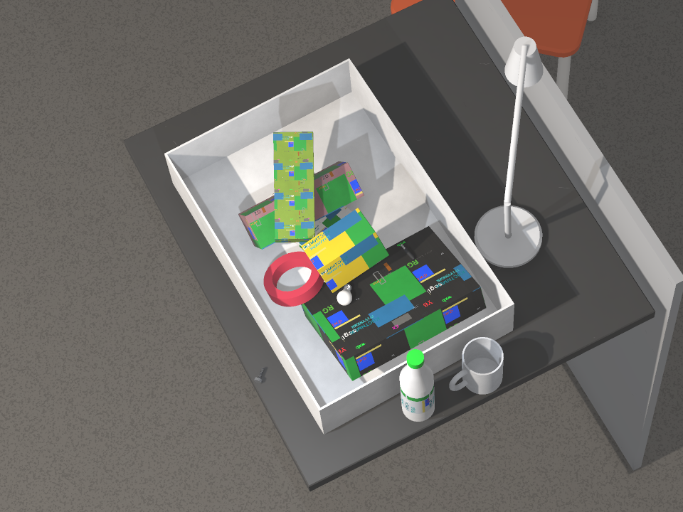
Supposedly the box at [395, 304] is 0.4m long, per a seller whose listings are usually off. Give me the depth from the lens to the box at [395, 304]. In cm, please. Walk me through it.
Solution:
Real span ≈ 28.6 cm
Opposite edges: (323, 339), (461, 264)
Span in pixels = √((461 - 323)² + (339 - 264)²) = 157 px
Focal length ≈ 1950 px
Distance from the camera = focal length × real span / span in pixels = 1950 × 28.6 / 157 = 355.2 cm
